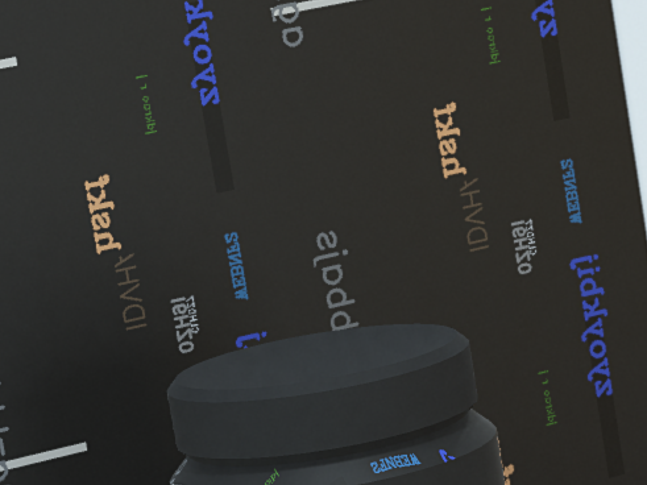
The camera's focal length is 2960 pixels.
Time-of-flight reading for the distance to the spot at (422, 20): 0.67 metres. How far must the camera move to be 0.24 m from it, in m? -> 0.43 m
